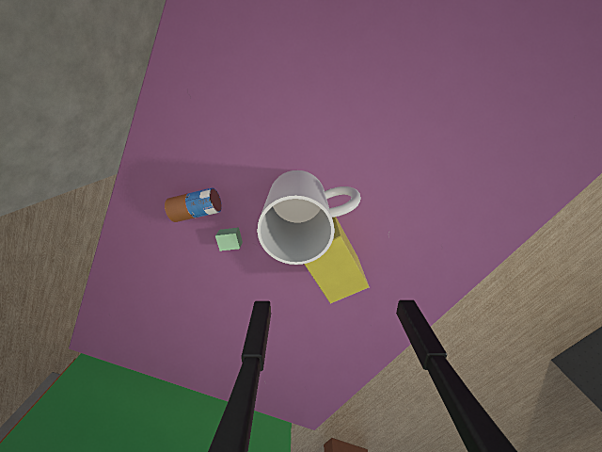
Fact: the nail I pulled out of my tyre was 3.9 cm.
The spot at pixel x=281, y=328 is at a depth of 44 cm.
